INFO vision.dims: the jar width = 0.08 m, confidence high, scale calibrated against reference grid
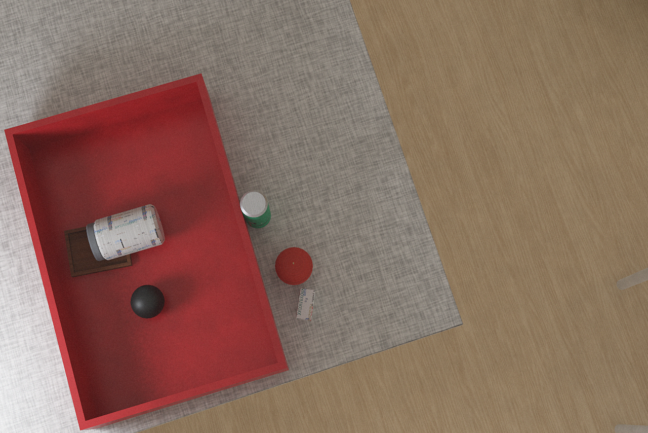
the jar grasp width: 0.08 m
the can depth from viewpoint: 1.93 m
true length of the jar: 0.14 m
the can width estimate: 0.05 m
